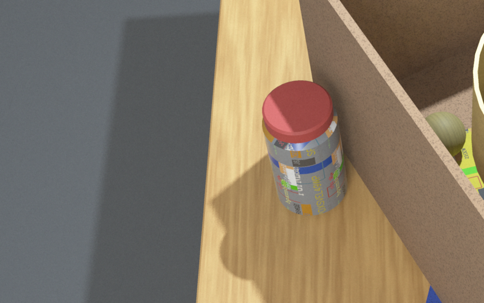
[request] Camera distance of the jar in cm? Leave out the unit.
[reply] 110.6
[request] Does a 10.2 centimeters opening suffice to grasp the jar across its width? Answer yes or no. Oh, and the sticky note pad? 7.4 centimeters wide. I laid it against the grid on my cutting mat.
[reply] Yes
